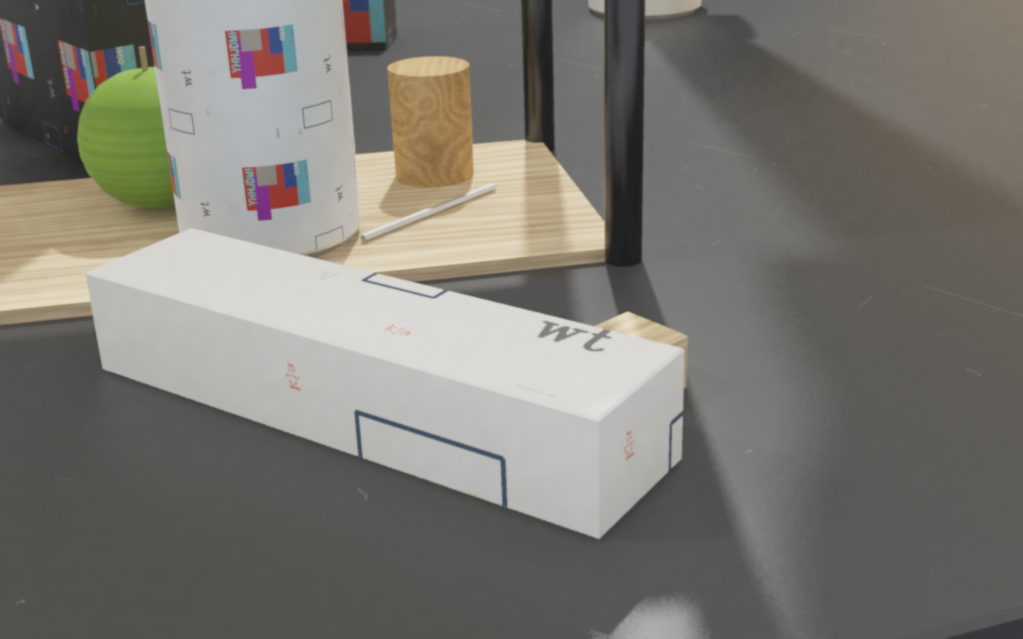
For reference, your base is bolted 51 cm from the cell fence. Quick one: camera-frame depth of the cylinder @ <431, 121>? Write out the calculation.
Real size ~ 3.6 cm
Edges: (391, 125), (470, 119)
Size in pixels = sqrt((470 - 391)**2 + (125 - 119)**2) = 79 px
Focal length ~ 1280 px
Distance from the camera = focal length * real size / size in pixels = 1280 * 3.6 / 79 = 58.3 cm
